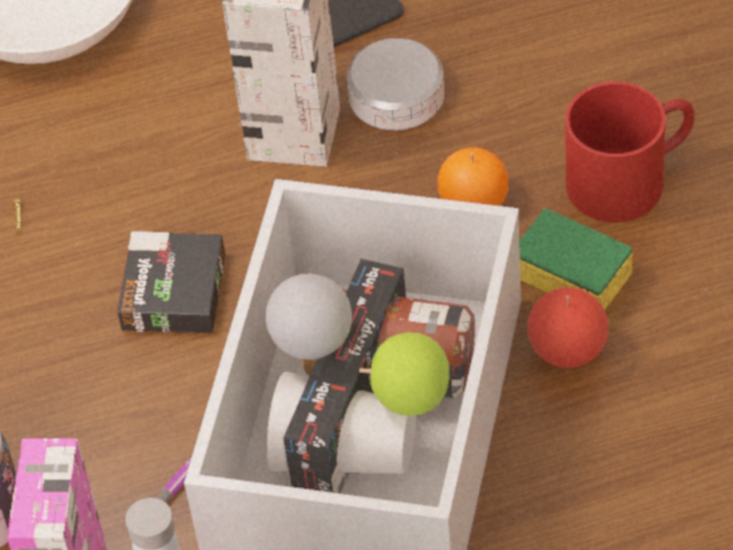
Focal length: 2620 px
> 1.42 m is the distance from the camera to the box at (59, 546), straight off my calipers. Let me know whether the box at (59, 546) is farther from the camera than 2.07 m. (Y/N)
N
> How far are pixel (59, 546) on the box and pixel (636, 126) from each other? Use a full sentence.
In the real scene, pixel (59, 546) on the box and pixel (636, 126) are separated by 0.5 m, point to point.
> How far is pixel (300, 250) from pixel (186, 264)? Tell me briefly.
The distance from pixel (300, 250) to pixel (186, 264) is 0.07 m.
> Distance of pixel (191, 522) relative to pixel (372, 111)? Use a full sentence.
The segment joining pixel (372, 111) and pixel (191, 522) has a length of 0.32 m.
